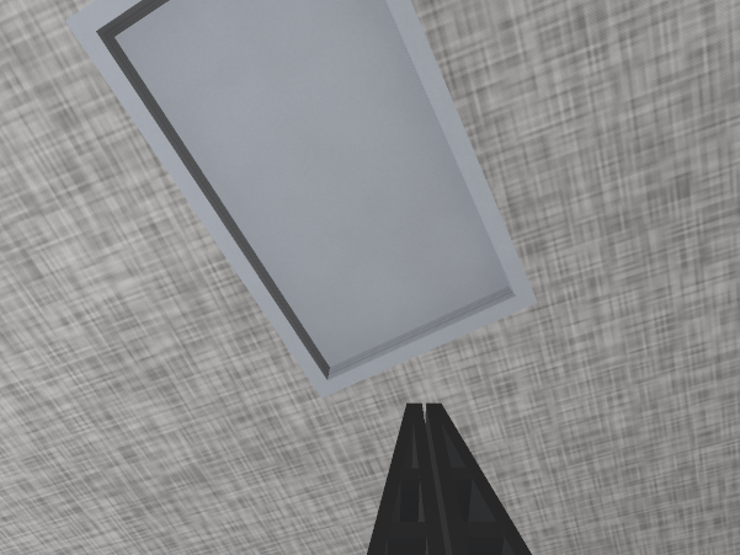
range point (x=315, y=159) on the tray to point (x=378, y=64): 3 cm
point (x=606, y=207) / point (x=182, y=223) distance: 12 cm
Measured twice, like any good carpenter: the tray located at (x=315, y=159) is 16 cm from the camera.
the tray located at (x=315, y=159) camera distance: 16 cm
